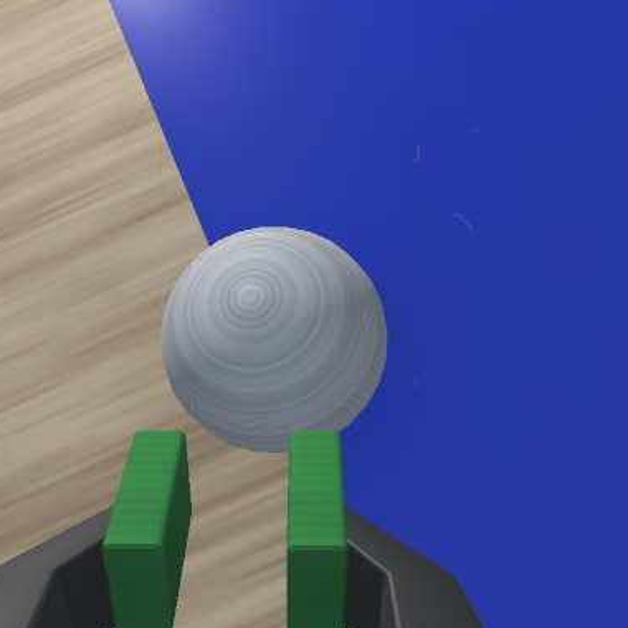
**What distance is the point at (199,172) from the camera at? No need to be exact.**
The point at (199,172) sits about 12 in away.

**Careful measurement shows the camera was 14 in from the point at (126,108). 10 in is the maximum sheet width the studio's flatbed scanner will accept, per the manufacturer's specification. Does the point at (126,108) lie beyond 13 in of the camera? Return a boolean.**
True

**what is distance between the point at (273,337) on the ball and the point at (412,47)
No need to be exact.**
Straight line: 7 in.

